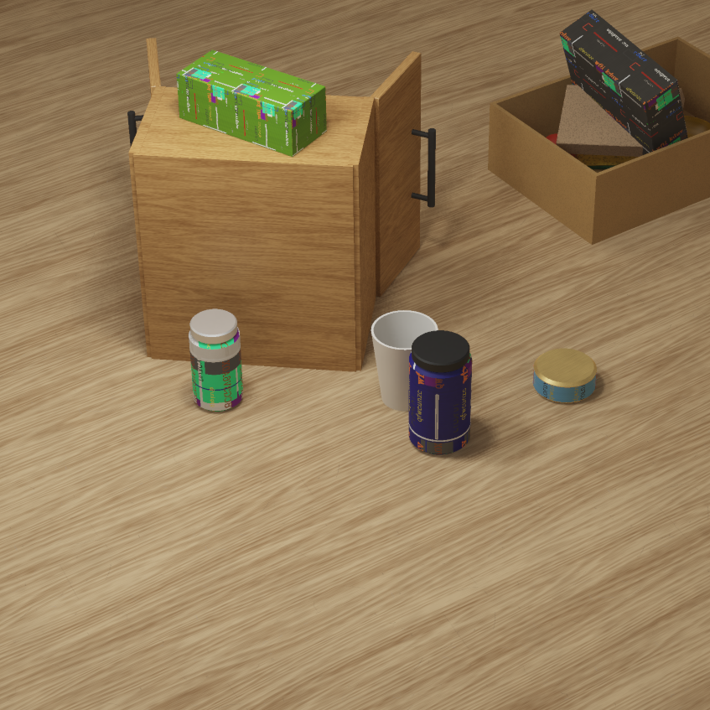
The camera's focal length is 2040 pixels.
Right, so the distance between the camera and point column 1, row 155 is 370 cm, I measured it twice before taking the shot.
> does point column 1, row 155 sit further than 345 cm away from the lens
Yes.
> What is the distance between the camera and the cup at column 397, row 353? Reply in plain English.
301 cm.
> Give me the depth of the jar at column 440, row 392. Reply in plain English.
The camera is 293 cm from the jar at column 440, row 392.
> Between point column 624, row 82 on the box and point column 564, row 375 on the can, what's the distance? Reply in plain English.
59 cm
